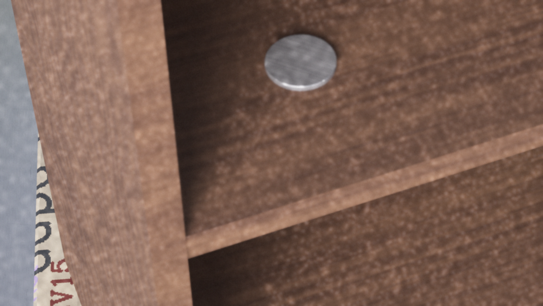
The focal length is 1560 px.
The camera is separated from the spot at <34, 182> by 1.82 meters.
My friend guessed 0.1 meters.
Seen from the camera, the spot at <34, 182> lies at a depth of 1.82 meters.
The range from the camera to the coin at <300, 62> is 0.5 meters.
